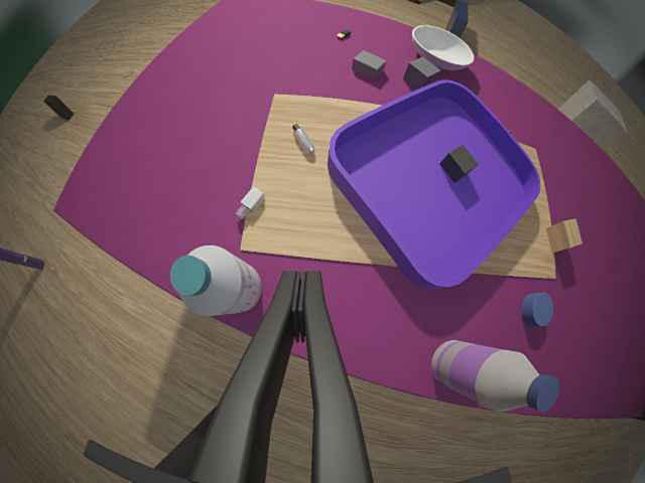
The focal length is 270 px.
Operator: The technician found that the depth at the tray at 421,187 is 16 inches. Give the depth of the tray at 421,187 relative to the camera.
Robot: 16 inches.
